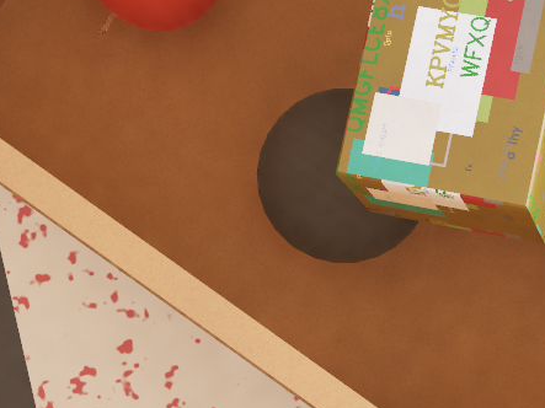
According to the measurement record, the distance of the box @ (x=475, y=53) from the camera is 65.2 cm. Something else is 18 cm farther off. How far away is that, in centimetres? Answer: 83.2 cm
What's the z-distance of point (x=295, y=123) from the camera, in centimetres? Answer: 75 cm
